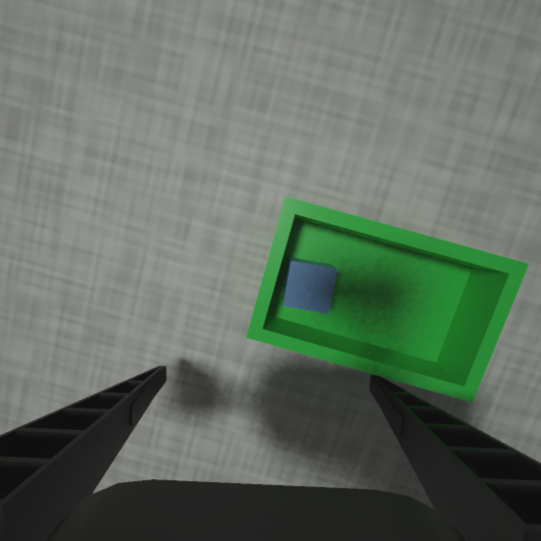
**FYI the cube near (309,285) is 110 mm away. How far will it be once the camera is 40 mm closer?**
70 mm.

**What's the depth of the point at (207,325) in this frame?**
~136 mm.

